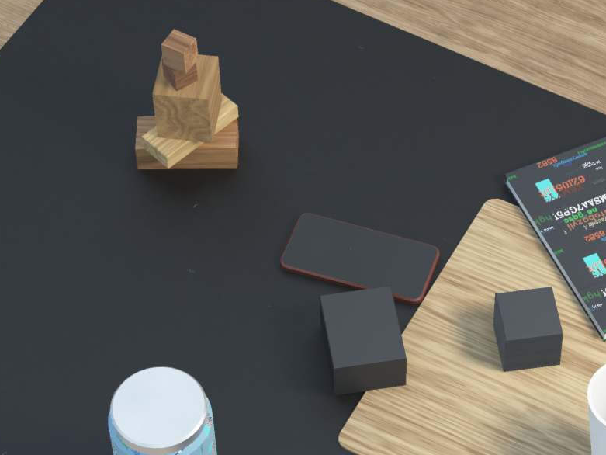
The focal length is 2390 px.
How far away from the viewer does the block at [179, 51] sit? around 2.2 m
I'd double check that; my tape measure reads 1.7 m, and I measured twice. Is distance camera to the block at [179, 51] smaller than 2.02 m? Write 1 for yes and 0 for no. 1
